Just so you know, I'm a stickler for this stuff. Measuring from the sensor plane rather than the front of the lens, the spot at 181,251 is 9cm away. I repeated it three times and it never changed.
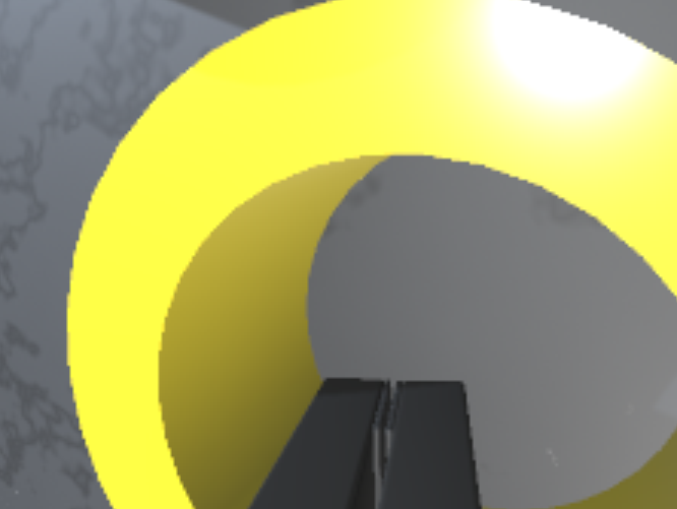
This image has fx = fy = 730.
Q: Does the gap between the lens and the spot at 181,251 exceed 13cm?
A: No
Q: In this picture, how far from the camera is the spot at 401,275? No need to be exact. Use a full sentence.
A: The depth of the spot at 401,275 is 13cm.
